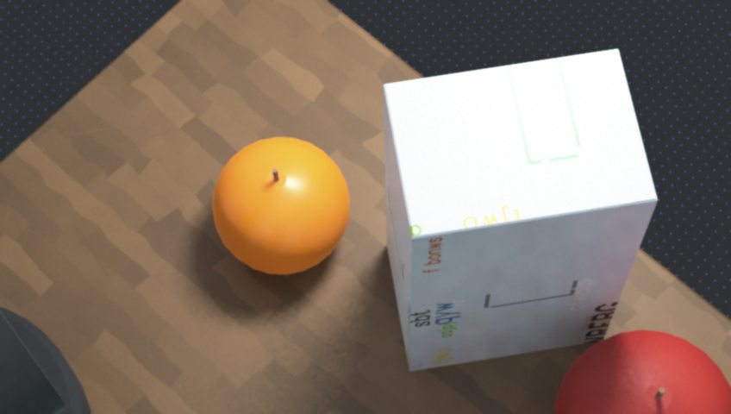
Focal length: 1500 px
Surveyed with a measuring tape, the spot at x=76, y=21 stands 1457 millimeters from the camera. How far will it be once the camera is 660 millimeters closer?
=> 797 millimeters
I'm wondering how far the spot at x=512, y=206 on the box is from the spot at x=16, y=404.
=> approximately 202 millimeters
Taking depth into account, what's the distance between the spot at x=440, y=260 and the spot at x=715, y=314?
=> approximately 192 millimeters
